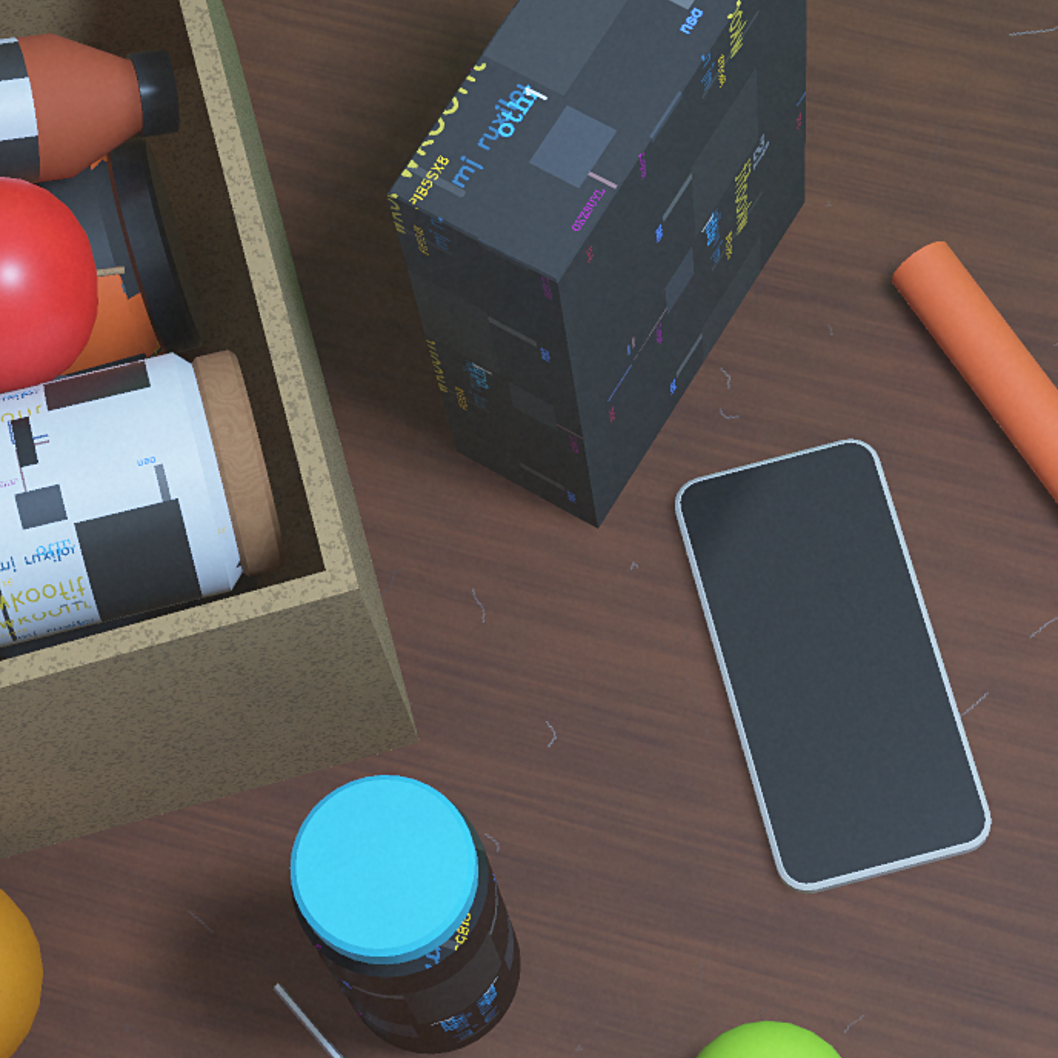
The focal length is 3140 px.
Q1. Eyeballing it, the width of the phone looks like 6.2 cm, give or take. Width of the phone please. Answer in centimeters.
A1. 7.6

